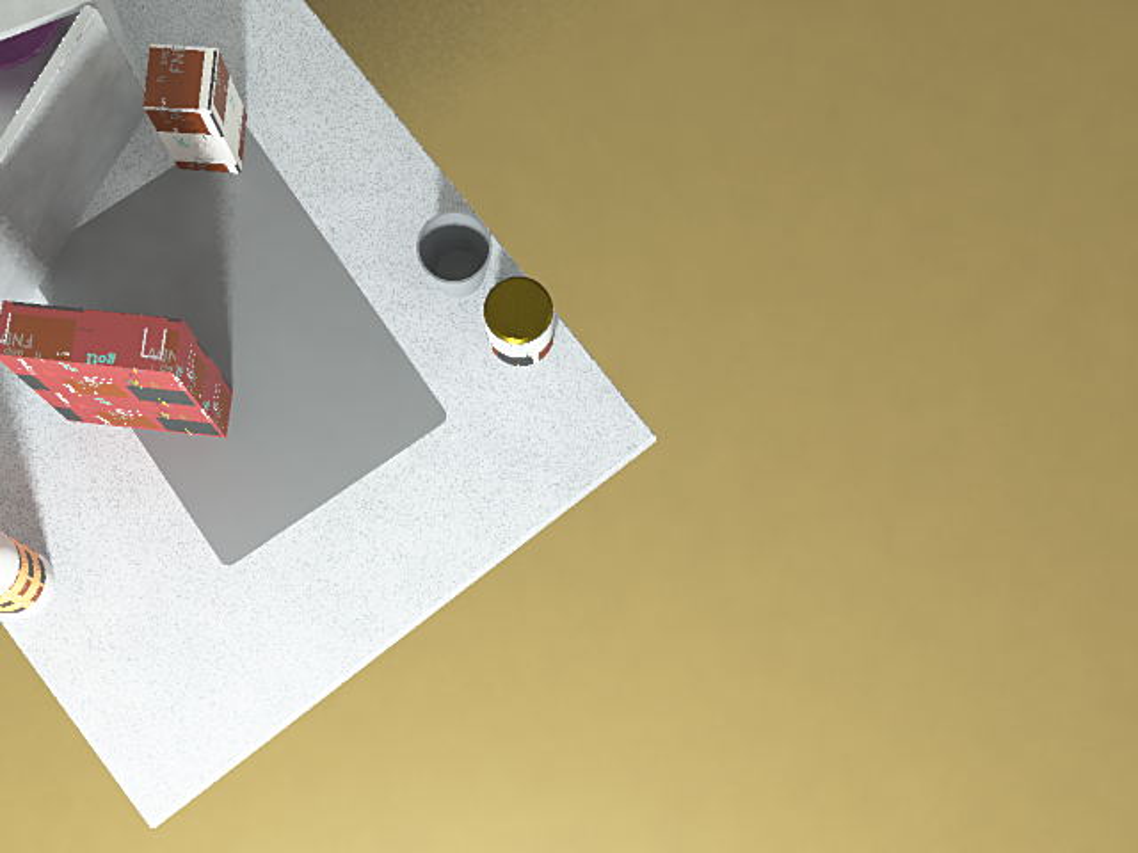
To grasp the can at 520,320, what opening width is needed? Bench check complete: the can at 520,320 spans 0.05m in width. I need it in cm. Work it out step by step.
Physical span = 5.0 cm (as stated)
Answer: 5.0 cm
